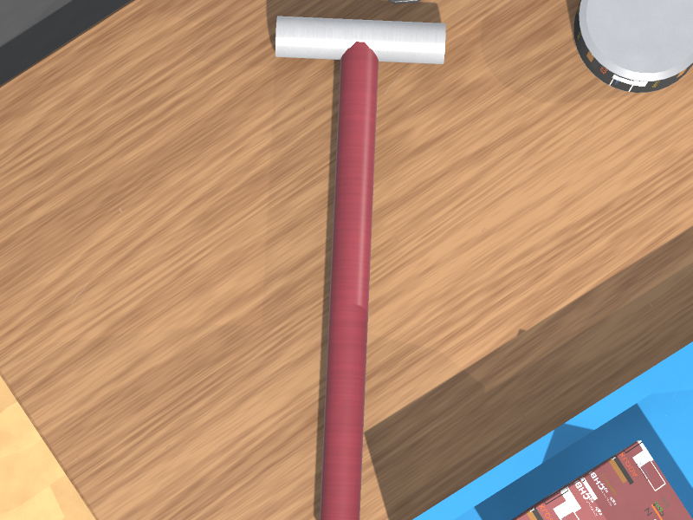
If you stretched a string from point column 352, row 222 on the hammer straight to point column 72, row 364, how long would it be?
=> Roughly 20.1cm in a straight line.
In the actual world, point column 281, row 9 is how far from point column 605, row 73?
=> 21.9cm or so.
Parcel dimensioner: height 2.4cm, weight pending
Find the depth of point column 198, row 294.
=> The depth is 114.3cm.
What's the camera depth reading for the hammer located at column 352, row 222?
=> About 112.7cm from the camera.
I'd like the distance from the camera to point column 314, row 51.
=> The camera is 115.3cm from point column 314, row 51.
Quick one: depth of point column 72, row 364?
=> I'd estimate 113.4cm.
